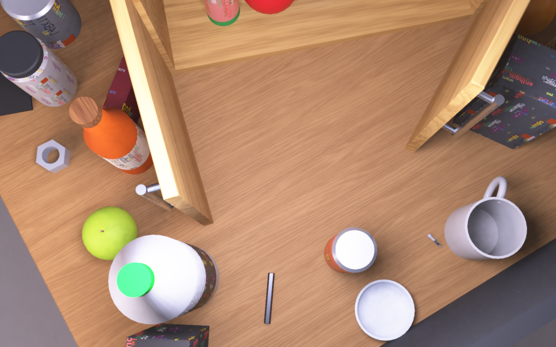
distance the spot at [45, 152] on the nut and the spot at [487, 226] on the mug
Roughly 62.5 cm.
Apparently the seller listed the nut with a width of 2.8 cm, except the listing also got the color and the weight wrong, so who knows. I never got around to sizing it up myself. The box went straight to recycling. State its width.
I'd put it at 4.9 cm.
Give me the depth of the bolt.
It's roughly 83.5 cm from the lens.
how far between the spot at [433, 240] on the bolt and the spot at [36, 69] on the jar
About 56.6 cm, straight-line.
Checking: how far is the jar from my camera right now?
74.8 cm from the camera.
